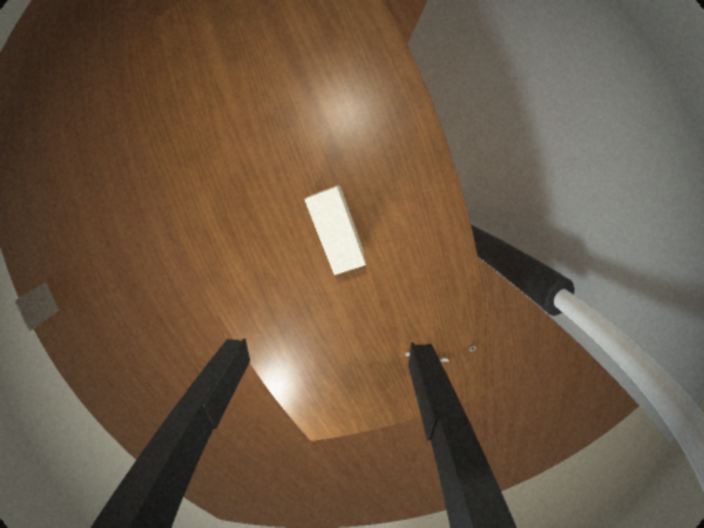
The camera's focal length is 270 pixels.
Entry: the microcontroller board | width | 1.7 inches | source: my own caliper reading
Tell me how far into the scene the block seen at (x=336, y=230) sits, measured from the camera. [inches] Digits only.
14.2

